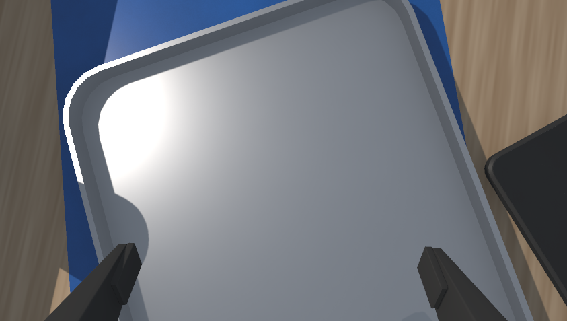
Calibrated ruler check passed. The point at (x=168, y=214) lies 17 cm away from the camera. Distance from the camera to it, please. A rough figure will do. 17 cm.
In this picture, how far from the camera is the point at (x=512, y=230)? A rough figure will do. 16 cm.
